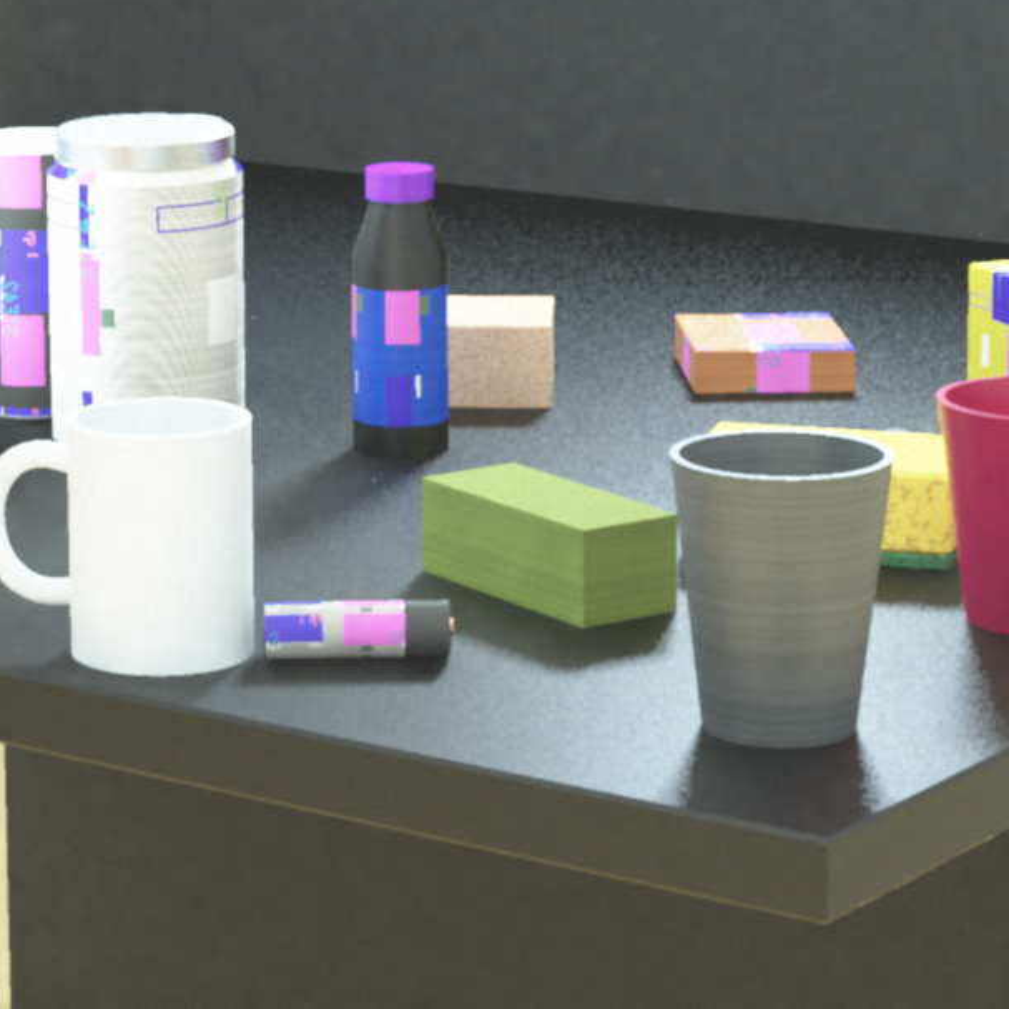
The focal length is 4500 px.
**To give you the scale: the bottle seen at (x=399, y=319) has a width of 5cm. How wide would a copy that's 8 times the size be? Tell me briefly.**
It works out to 40cm.

